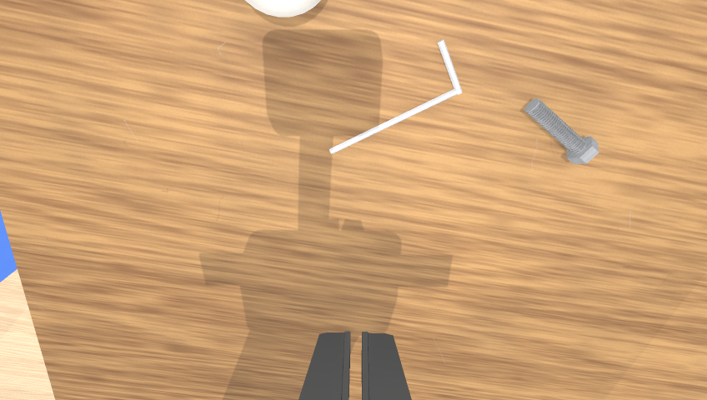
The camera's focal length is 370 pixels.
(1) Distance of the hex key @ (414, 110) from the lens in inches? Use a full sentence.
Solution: The hex key @ (414, 110) sits 7 inches from the camera.
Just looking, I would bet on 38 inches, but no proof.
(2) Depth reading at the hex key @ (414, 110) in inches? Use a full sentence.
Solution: The camera sees the hex key @ (414, 110) at a depth of 7 inches.
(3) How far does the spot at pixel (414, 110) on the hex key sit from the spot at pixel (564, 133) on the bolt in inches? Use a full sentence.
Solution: Measured point to point, the spot at pixel (564, 133) on the bolt and the spot at pixel (414, 110) on the hex key are 2.8 inches apart.
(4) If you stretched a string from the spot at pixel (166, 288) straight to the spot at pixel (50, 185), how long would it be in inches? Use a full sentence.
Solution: Taking depth into account, the spot at pixel (166, 288) and the spot at pixel (50, 185) are 3.3 inches apart.
